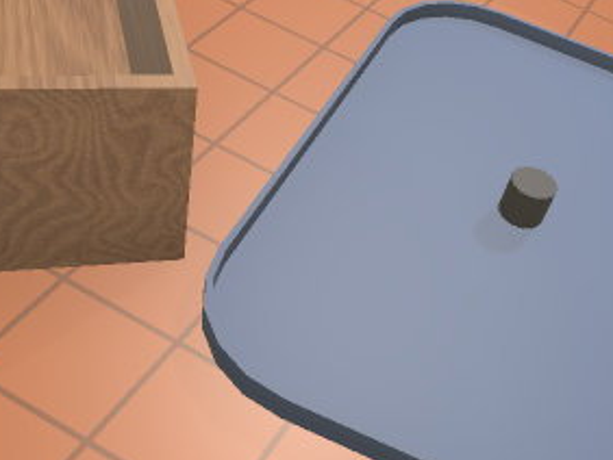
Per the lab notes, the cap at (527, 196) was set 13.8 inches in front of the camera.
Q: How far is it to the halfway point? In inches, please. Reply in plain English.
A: It works out to 6.9 inches.
